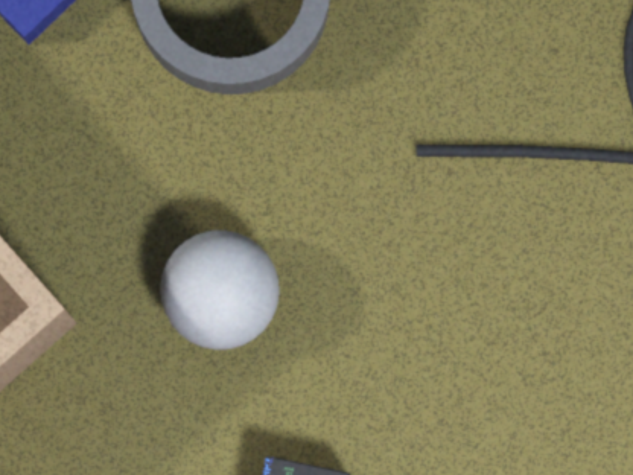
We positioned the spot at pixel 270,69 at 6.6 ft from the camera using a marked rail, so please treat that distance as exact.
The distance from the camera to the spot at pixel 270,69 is 6.6 ft.
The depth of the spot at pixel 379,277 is 6.7 ft.
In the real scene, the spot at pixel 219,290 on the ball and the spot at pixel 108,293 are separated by 0.3 ft, point to point.
